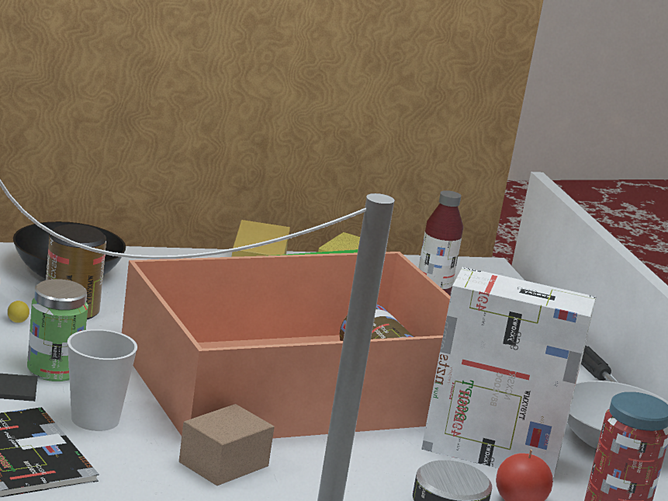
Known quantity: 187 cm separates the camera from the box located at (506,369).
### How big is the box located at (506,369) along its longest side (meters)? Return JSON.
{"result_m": 0.22}

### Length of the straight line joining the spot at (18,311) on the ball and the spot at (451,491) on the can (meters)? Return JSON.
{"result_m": 0.64}

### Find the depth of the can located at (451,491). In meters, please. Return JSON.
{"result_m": 1.78}

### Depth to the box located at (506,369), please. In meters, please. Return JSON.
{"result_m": 1.87}

